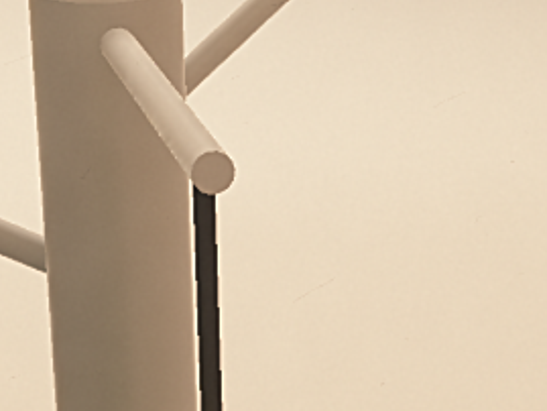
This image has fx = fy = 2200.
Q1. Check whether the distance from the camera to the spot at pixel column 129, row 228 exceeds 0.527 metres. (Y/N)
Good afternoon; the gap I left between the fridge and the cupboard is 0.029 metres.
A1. N.

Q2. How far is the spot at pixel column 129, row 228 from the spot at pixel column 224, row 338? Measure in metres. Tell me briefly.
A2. The distance is about 0.439 metres.

